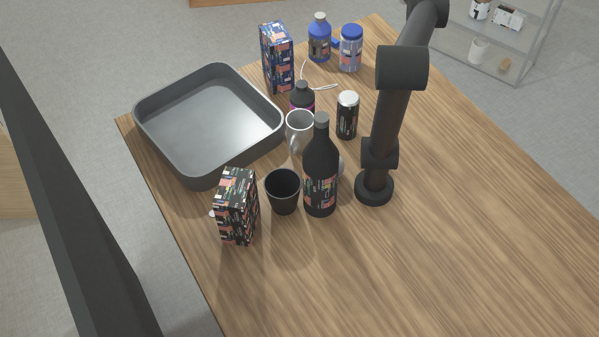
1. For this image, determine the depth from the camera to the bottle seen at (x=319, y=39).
1.473 m
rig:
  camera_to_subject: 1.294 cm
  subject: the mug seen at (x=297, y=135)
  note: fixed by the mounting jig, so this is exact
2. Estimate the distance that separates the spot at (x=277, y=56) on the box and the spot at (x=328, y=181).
0.405 m
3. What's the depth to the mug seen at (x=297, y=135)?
I think there's been a mix-up: it looks like 1.294 m, not 1.294 cm.
